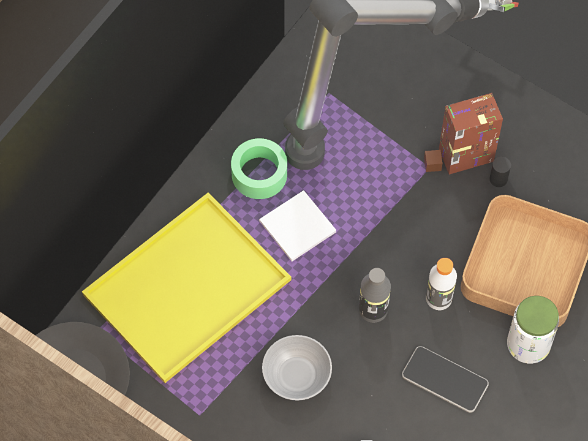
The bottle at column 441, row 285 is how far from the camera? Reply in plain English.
Close to 3.53m.

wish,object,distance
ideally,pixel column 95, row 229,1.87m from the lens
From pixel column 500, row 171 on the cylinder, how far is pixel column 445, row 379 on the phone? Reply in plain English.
Approximately 0.43m.

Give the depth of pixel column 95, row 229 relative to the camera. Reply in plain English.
Somewhere near 3.99m.

